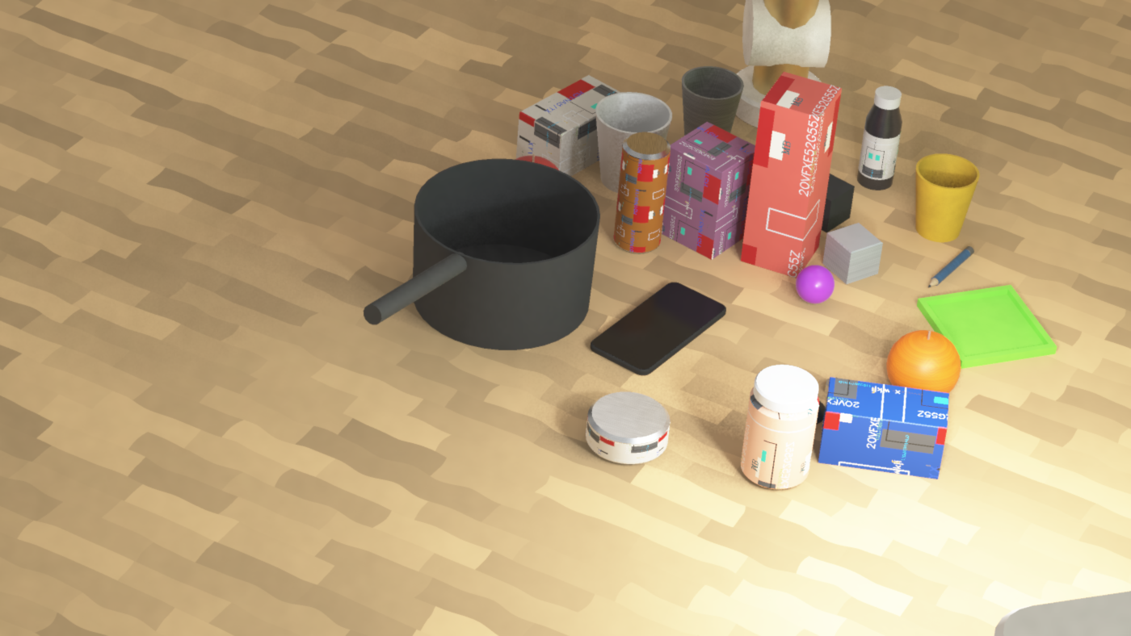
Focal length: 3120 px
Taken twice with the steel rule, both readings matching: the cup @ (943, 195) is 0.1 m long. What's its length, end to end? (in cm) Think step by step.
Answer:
True span = 10.0 cm, as given
No estimate is needed, so the answer is 10.0 cm.
